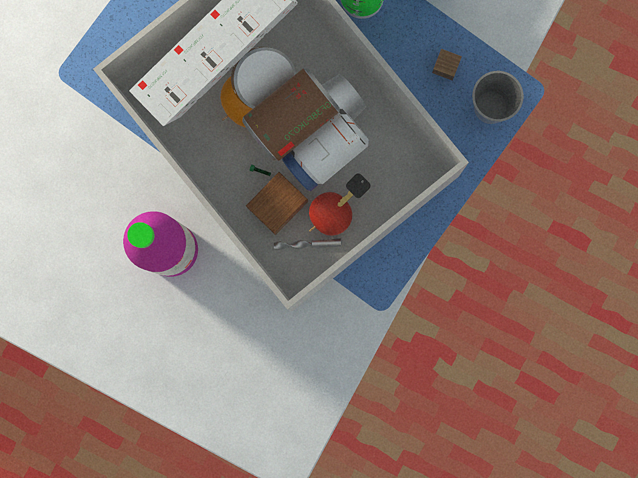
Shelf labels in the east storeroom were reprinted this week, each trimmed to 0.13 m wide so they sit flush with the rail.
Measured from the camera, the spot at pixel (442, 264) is 2.89 m away.
